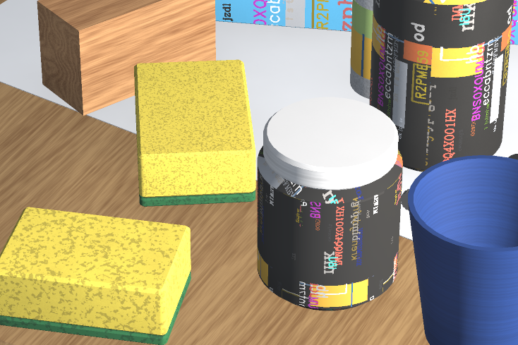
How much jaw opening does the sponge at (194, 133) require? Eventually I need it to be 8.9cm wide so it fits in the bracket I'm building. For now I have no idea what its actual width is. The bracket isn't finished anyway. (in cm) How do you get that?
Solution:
Distance from the camera: about 117.7 cm
Edge pixels: (136, 135), (252, 130)
Size in the image = sqrt((252 - 136)^2 + (135 - 130)^2) = 116 px
Focal length: about 1940 px
Physical size = distance from the camera * size in the image / focal length = 117.7 * 116 / 1940 = 7.0 cm
